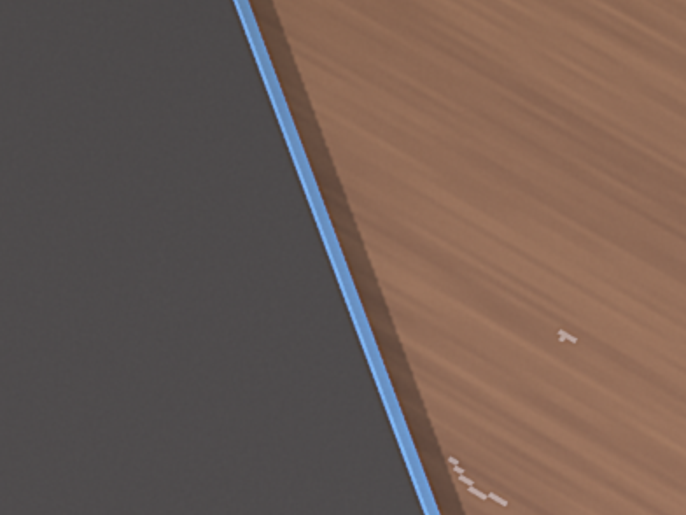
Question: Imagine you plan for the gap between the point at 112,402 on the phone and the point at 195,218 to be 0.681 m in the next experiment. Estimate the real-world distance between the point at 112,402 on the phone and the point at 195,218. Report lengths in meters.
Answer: 0.031

